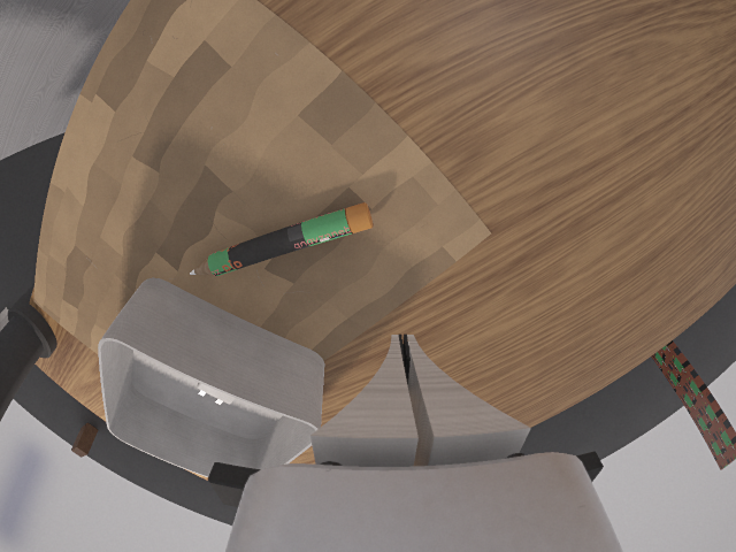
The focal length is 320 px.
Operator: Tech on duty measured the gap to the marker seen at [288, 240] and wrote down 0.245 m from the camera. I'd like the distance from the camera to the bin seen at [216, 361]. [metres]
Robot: 0.258
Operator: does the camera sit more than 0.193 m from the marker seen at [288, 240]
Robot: yes
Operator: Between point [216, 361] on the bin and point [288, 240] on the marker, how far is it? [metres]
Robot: 0.126
